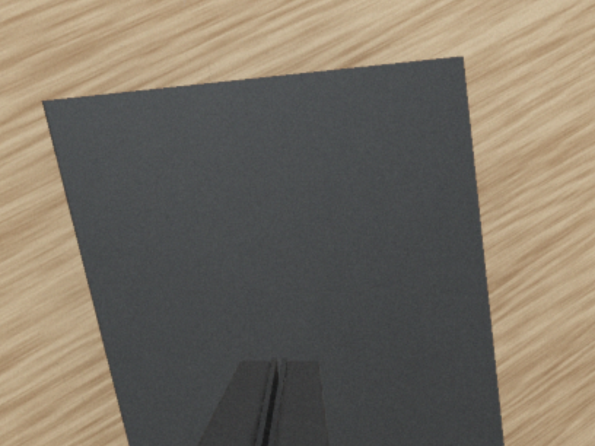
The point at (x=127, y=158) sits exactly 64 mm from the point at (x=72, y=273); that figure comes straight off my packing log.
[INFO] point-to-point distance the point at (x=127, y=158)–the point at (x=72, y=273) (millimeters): 64
